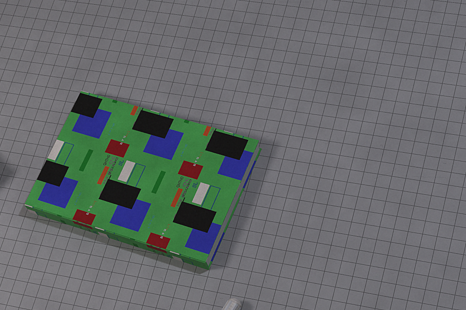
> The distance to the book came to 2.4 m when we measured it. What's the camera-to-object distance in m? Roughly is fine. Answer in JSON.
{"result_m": 2.4}
